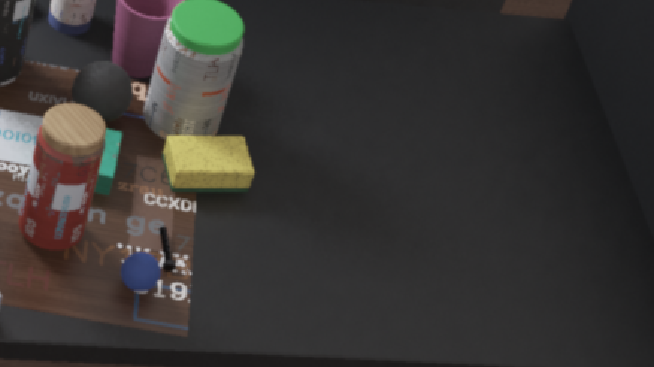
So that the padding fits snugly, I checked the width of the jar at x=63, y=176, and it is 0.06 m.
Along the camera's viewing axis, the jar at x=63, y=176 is 1.77 m out.
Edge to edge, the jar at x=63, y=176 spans 0.06 m.
